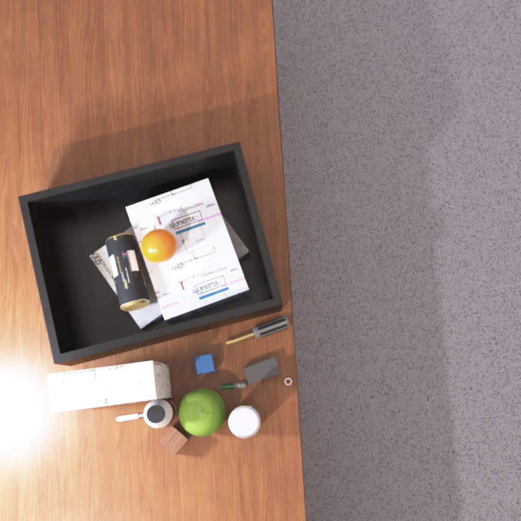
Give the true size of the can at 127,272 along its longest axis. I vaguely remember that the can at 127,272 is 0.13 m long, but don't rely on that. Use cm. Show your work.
Distance from the camera: about 135.2 cm
Edges: (118, 233), (136, 309)
Size in the image = sqrt((136 - 118)^2 + (309 - 233)^2) = 78 px
Focal length: about 760 px
True size = distance from the camera * size in the image / focal length = 135.2 * 78 / 760 = 13.9 cm
